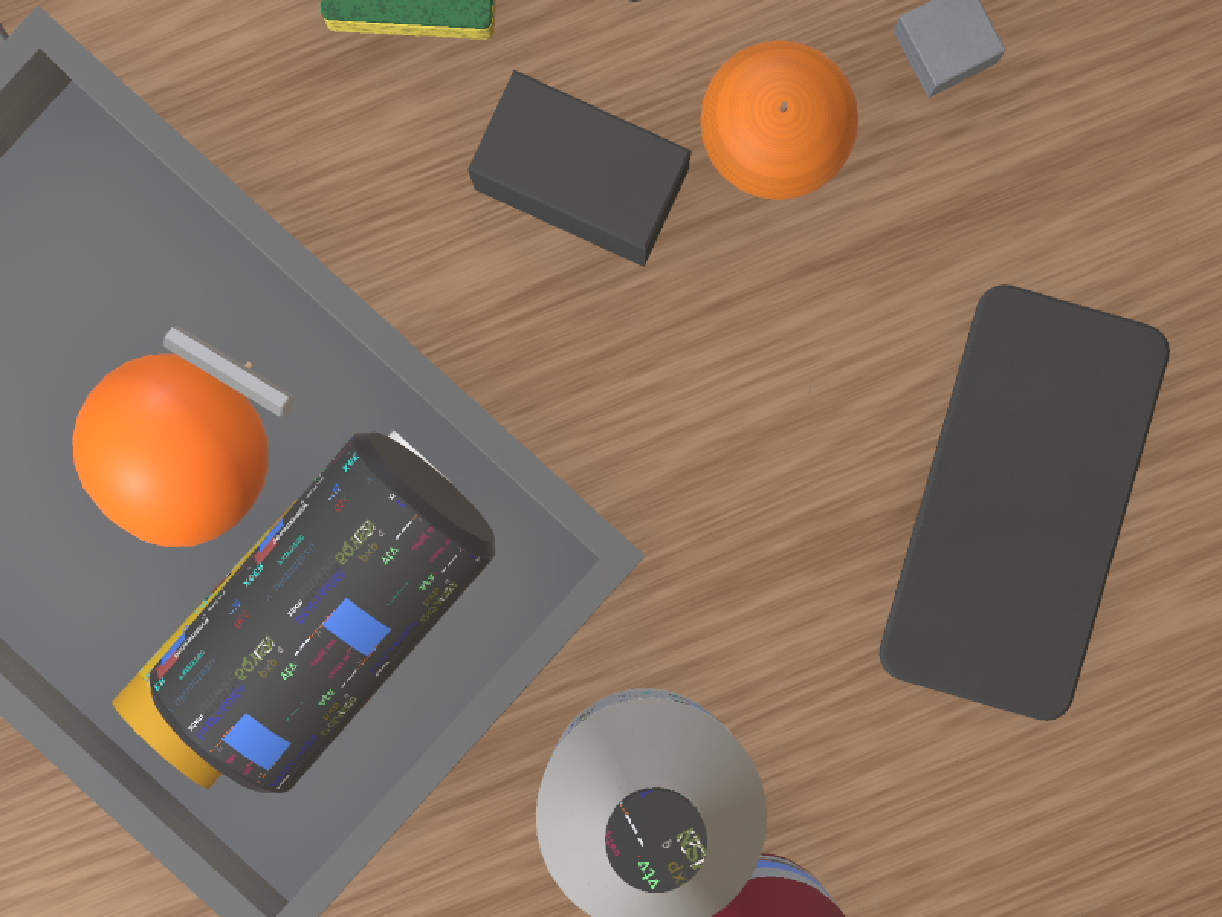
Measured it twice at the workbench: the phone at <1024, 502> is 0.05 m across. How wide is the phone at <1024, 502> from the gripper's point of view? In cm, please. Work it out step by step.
True size ≈ 5.0 cm (your figure)
So the width is 5.0 cm.
